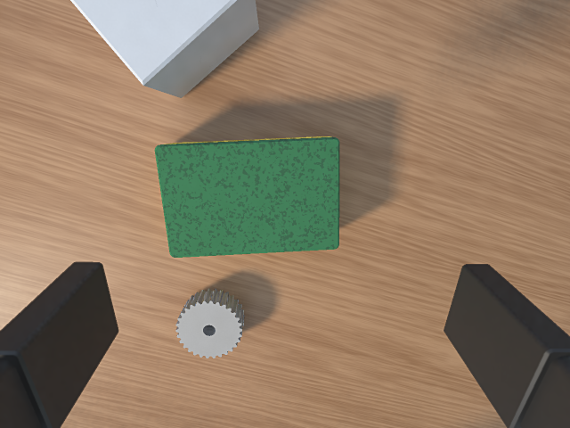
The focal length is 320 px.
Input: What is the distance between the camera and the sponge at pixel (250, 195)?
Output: 17.1 cm
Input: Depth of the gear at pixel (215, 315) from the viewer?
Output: 20 cm
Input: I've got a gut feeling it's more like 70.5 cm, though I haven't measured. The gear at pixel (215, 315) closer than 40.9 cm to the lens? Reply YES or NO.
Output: YES
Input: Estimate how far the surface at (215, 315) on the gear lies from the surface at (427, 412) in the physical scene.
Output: 18.5 cm
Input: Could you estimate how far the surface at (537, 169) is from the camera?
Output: 20 cm
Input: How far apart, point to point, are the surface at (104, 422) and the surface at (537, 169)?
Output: 35 cm
